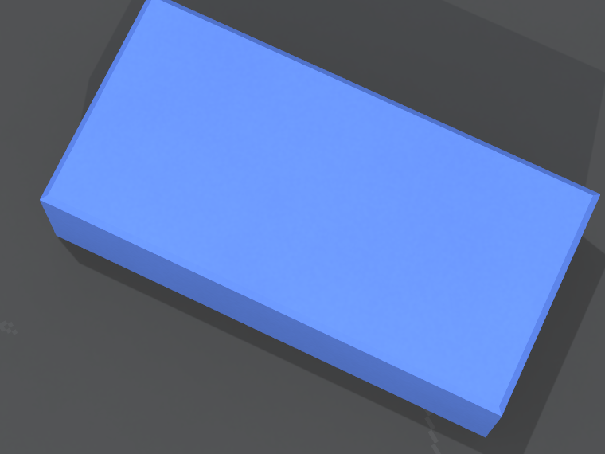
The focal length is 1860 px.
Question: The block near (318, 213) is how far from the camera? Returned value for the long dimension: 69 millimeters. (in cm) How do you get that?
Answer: Actual size = 6.9 cm (as stated)
Opposite edges: (89, 109), (545, 316)
Size in pixels = sqrt((545 - 89)^2 + (316 - 109)^2) = 501 px
Depth = focal length * actual size / size in pixels = 1860 * 6.9 / 501 = 25.6 cm
